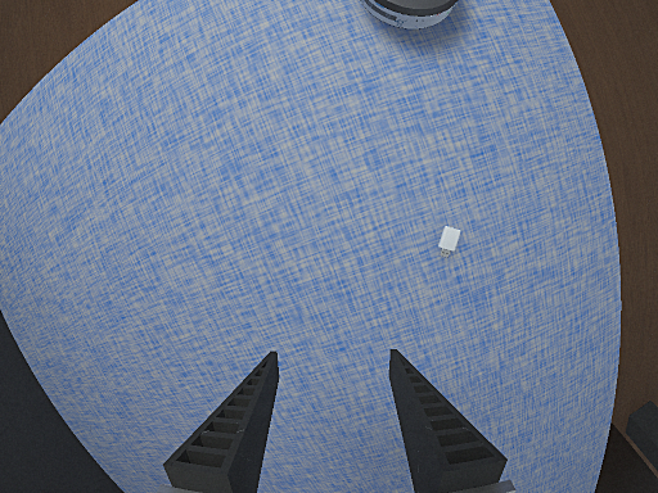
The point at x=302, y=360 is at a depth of 0.304 meters.
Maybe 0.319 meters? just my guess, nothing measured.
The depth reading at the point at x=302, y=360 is 0.304 meters.
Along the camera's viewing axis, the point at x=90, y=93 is 0.253 meters out.
